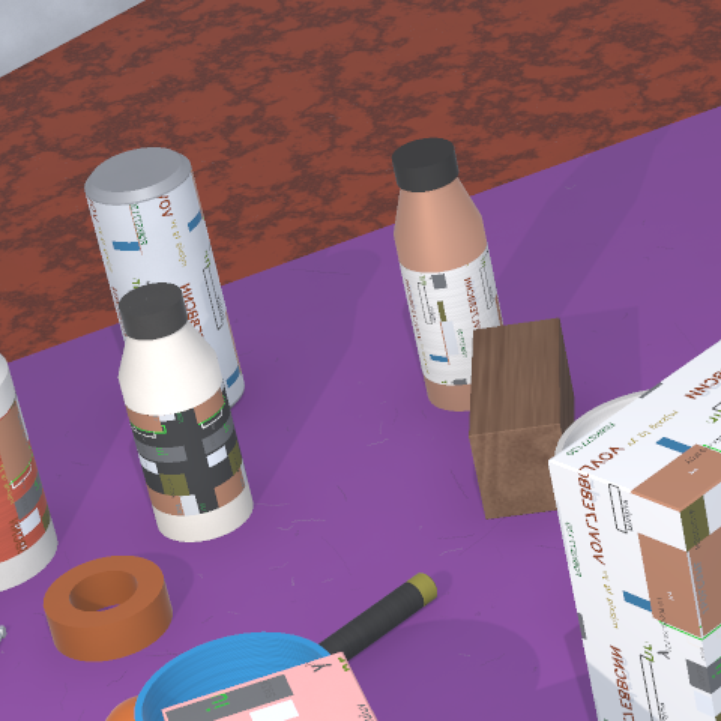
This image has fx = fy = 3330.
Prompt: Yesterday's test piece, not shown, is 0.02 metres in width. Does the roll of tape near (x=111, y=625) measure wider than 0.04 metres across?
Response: Yes.

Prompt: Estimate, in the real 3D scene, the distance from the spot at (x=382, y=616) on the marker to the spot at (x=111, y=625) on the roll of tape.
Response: 0.12 metres.

